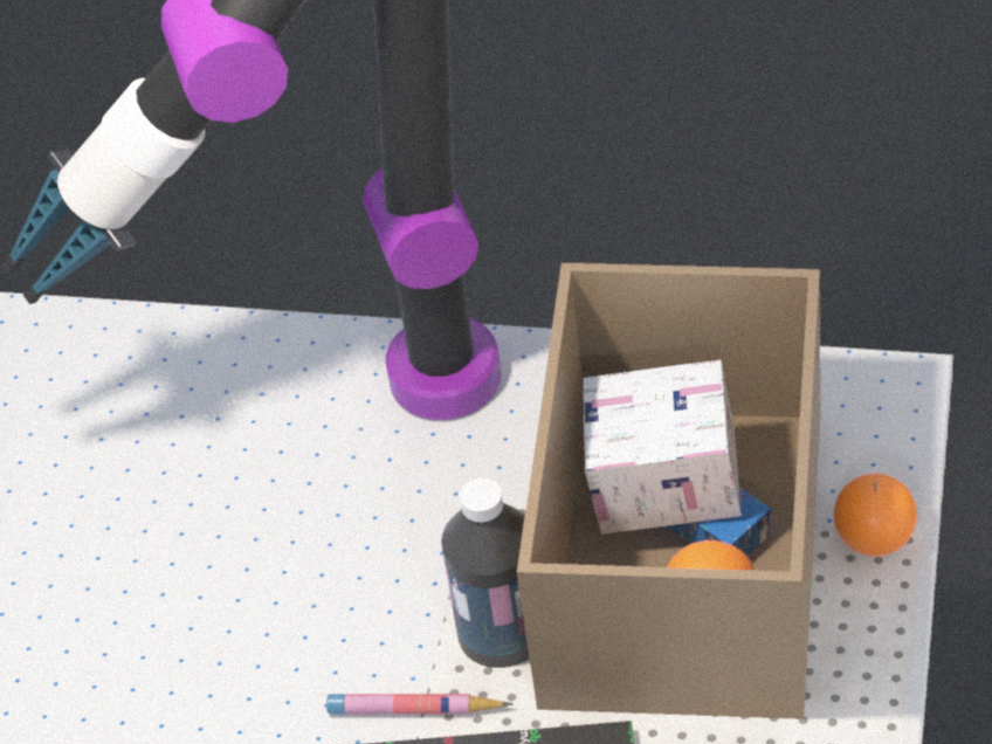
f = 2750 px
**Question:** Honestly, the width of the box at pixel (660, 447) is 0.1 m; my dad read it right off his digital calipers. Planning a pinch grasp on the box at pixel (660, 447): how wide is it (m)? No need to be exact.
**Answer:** 0.1 m

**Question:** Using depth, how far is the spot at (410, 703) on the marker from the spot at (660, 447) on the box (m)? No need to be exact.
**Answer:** 0.2 m

